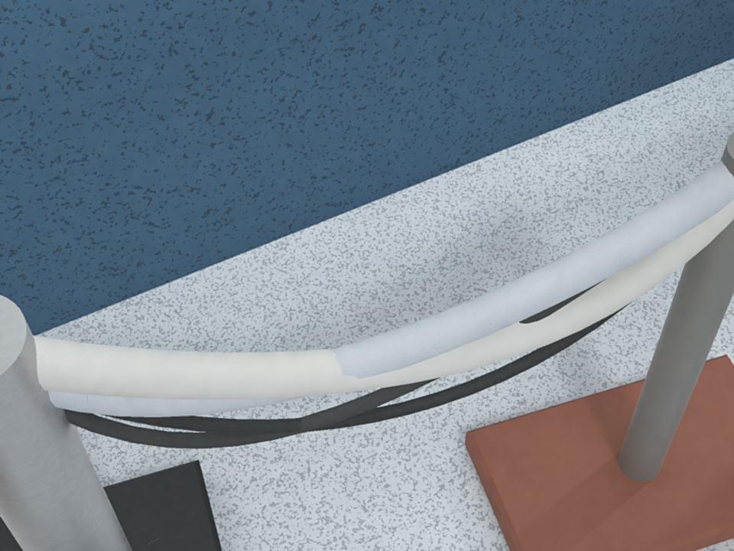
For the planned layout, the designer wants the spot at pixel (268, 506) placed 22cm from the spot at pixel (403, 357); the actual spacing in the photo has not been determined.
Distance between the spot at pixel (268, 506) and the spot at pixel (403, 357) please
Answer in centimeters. Taking depth into account, the spot at pixel (268, 506) and the spot at pixel (403, 357) are 16.3cm apart.
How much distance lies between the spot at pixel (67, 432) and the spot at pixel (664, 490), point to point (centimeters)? The 3D distance between the spot at pixel (67, 432) and the spot at pixel (664, 490) comes to 25.1cm.
